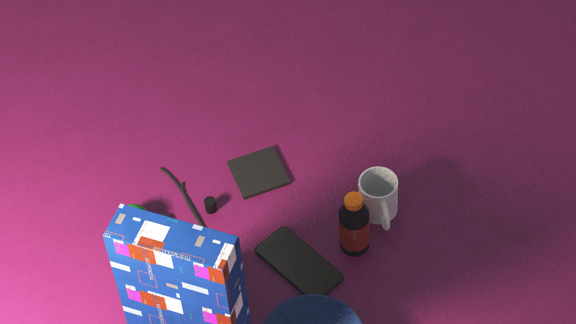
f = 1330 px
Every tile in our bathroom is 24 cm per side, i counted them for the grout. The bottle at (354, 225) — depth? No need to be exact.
215 cm
